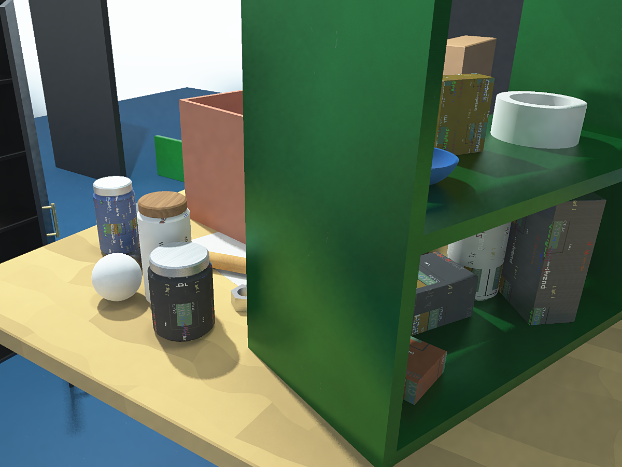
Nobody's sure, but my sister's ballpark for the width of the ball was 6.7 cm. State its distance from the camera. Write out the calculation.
Actual size ≈ 6.4 cm
Opposite edges: (92, 277), (141, 277)
Apparent size = 141 - 92 = 49 px
Focal length ≈ 570 px
Depth = focal length × actual size / apparent size = 570 × 6.4 / 49 = 74.4 cm
